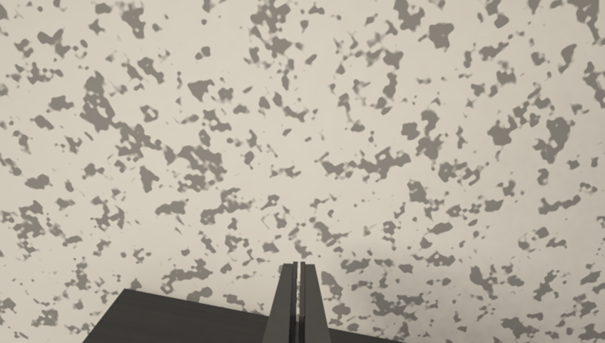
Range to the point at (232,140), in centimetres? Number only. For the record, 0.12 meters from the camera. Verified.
12

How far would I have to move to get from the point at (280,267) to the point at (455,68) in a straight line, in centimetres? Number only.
9.3

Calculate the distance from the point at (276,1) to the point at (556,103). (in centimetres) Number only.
9.6

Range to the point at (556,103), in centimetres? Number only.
11.5

